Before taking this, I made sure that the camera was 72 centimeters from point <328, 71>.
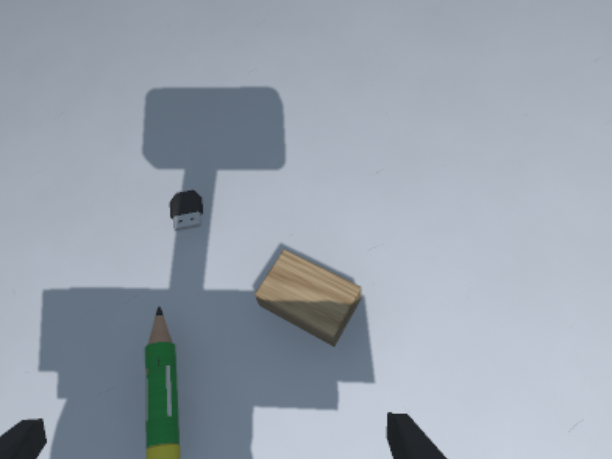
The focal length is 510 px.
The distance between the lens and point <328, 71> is 72 centimeters.
